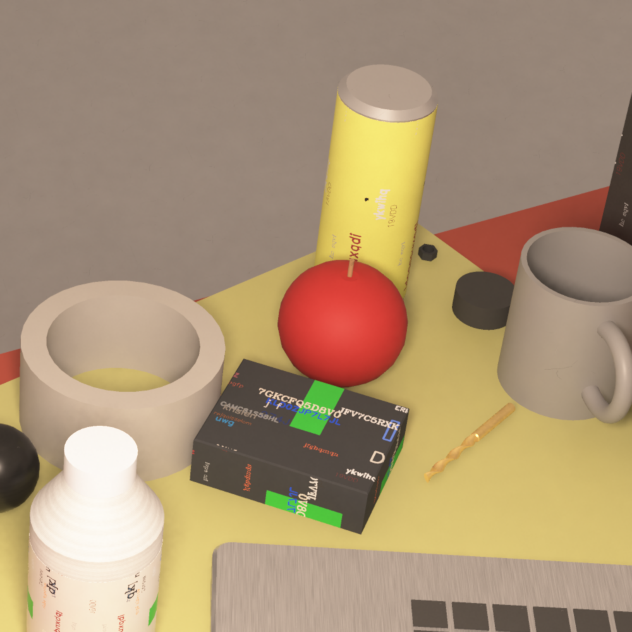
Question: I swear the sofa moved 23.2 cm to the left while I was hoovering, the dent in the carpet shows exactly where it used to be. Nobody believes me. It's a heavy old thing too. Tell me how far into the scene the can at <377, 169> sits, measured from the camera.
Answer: The camera is 104.7 cm from the can at <377, 169>.

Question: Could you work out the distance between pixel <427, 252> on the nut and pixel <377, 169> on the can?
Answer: Close to 12.8 cm.

